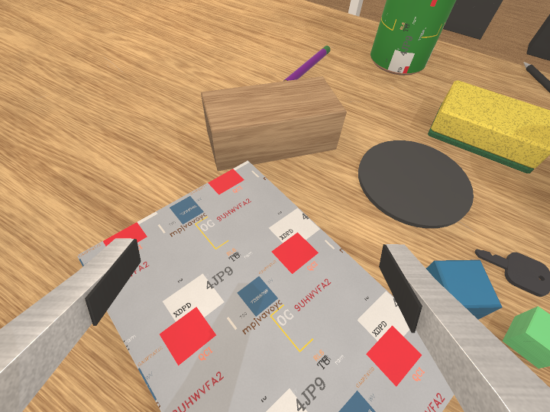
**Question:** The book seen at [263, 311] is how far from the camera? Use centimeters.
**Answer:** The book seen at [263, 311] sits about 17 cm away.

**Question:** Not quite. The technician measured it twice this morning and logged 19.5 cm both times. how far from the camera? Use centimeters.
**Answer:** Depth: 19.5 cm.

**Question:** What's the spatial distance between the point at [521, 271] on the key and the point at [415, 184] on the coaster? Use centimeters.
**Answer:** It comes to 10.7 cm.

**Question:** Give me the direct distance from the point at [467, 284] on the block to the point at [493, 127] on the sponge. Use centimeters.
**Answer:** I get 18.4 cm.

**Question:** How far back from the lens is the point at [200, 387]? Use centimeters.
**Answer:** The camera is 16.9 cm from the point at [200, 387].

